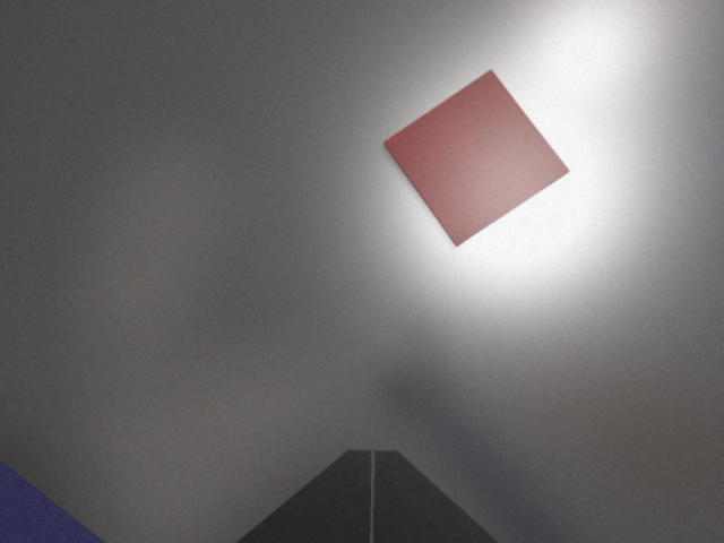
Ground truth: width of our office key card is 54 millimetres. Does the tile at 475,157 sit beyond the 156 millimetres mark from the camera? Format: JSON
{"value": true}

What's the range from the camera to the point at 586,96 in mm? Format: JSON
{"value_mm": 219}

